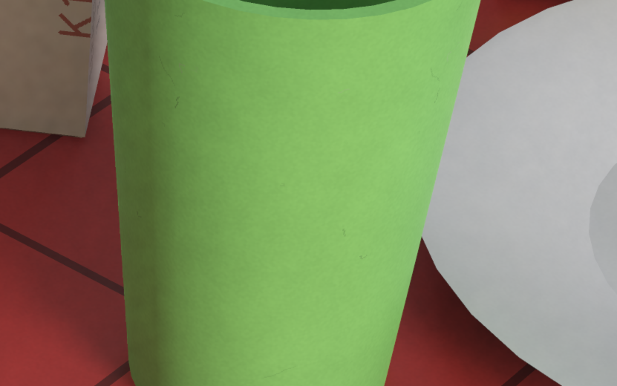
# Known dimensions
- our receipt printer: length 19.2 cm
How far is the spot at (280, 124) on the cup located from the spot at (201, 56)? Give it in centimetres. That's roughly 1.8 cm.
